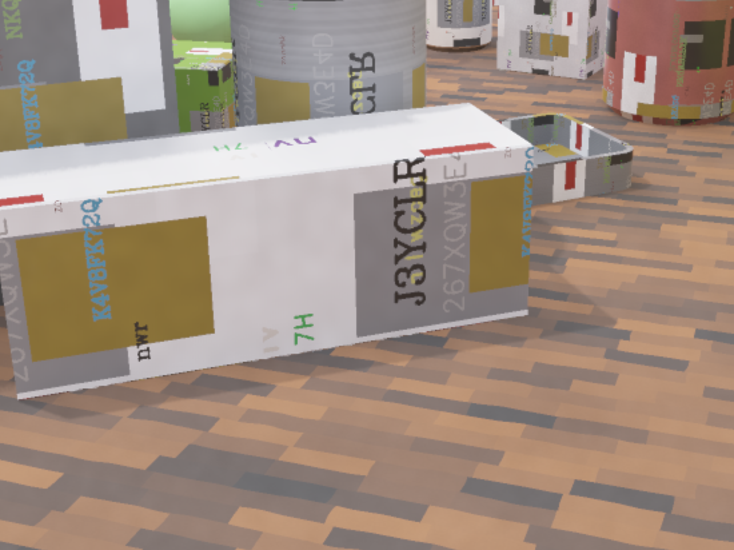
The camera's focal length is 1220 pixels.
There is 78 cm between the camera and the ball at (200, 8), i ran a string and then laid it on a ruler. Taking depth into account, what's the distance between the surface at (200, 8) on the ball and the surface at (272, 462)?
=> 49.1 cm
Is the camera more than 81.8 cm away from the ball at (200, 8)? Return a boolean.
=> False
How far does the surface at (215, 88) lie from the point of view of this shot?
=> 58.1 cm
